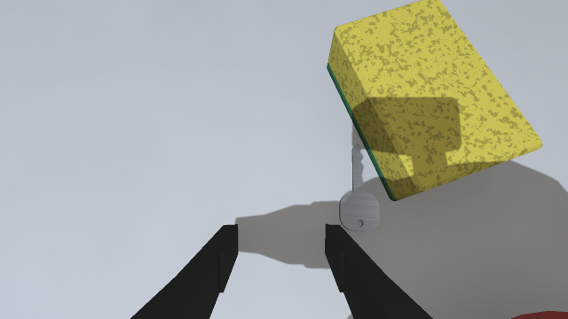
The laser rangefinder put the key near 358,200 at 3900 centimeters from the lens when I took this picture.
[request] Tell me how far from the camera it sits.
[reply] 3900 centimeters can't be right. It looks like about 14.5 centimeters.
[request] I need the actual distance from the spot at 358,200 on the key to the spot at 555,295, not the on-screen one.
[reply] 11.1 centimeters
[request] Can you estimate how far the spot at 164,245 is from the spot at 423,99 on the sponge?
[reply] 16.4 centimeters
